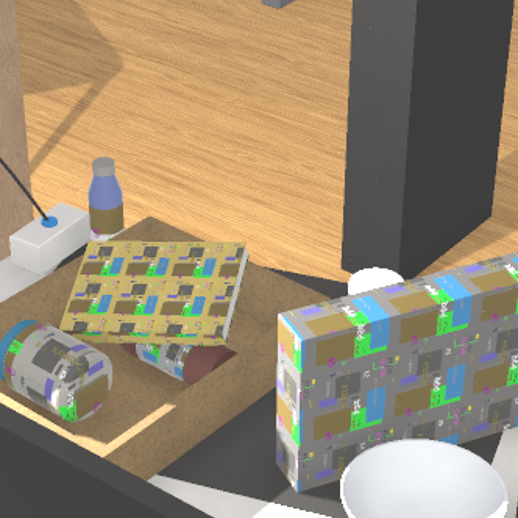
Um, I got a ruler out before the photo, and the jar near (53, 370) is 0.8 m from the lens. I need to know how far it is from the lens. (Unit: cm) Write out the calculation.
Distance = 80.0 cm (as stated)
So the depth is 80.0 cm.
